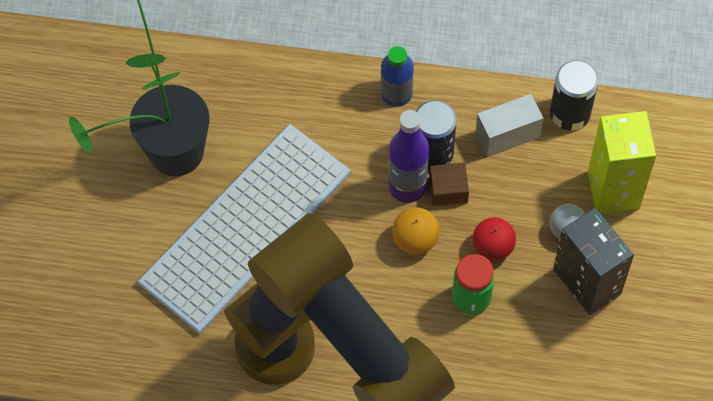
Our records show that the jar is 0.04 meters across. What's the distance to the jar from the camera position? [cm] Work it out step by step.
Physical size = 4.0 cm (your figure)
Opposite edges: (453, 281), (492, 286)
Size in the image = sqrt((492 - 453)^2 + (286 - 281)^2) = 39 px
Focal length: about 1860 px
Depth = focal length * physical size / size in the image = 1860 * 4.0 / 39 = 190.8 cm
